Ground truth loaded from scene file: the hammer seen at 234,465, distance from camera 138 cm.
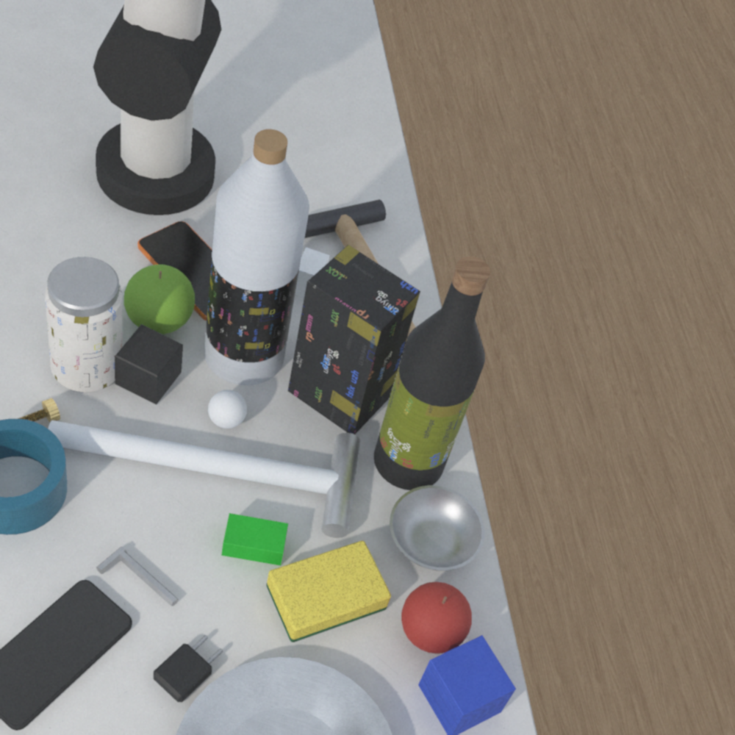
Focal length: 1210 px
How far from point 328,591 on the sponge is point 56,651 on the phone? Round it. I get 29 cm.
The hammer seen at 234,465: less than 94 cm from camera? no
